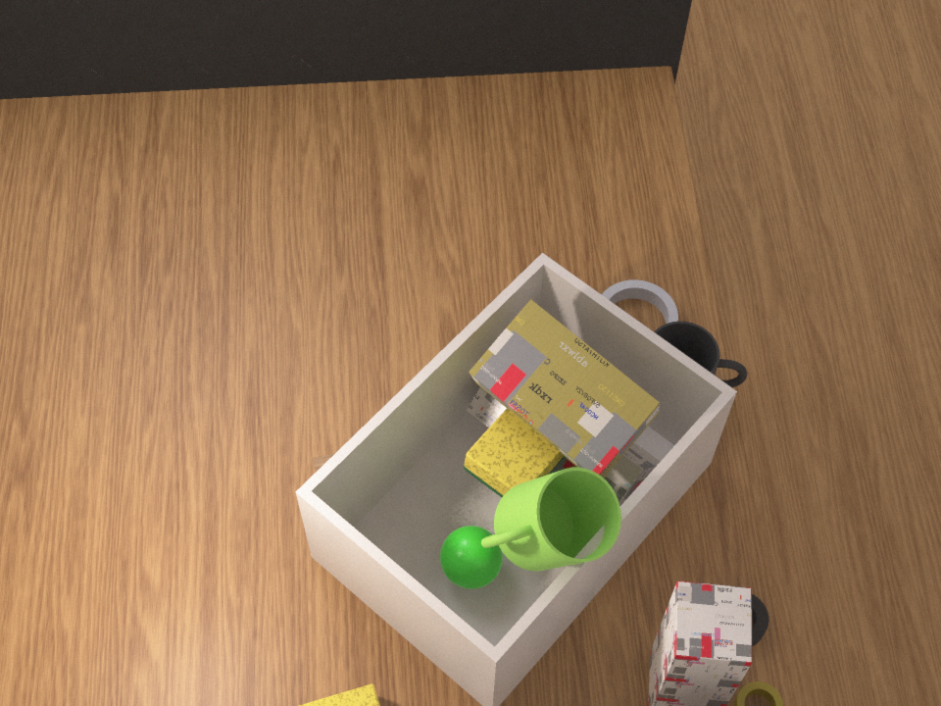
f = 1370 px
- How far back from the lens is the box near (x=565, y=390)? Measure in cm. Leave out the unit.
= 138
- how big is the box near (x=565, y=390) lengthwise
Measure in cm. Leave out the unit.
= 17
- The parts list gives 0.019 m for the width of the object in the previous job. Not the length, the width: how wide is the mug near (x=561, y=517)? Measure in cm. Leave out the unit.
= 9
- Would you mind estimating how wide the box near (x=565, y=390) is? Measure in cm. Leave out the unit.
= 10
